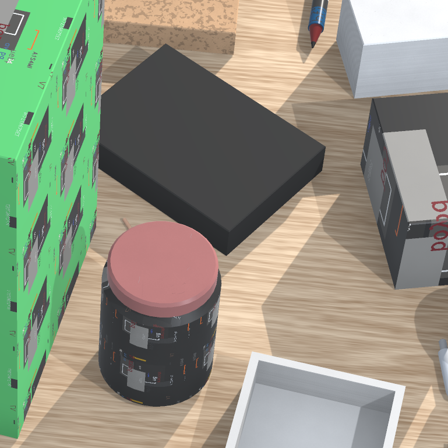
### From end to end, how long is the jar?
About 0.14 meters.

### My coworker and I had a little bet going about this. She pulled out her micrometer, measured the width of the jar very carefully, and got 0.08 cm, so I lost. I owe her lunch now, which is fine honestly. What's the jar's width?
Roughly 0.08 meters. The 0.08 cm figure must have the wrong number or unit.

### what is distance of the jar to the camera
About 1.48 meters.

